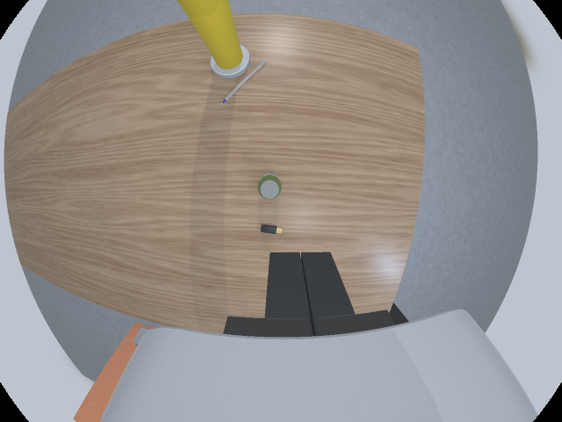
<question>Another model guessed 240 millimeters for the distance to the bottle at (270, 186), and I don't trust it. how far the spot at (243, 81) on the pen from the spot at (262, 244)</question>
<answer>I'd say 376 millimeters.</answer>
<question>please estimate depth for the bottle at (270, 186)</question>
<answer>Somewhere near 331 millimeters.</answer>
